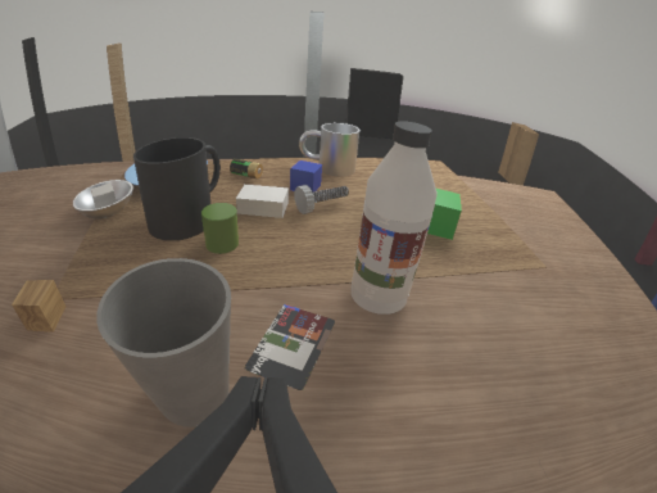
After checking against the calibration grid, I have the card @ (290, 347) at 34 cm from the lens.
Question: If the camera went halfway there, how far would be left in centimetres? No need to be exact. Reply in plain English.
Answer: That comes to 17 cm.

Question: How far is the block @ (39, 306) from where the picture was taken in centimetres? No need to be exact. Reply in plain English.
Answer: Seen from the camera, the block @ (39, 306) lies at a depth of 29 cm.

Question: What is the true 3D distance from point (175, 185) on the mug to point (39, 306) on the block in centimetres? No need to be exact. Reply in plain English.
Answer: A straight line from point (175, 185) on the mug to point (39, 306) on the block would be 22 cm long.

